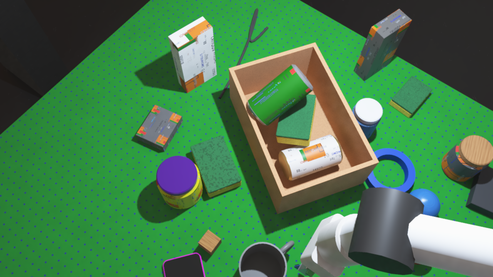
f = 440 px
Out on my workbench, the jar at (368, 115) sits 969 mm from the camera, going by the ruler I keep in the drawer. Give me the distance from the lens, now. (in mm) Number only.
969
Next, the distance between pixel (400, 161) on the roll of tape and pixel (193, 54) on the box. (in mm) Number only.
530
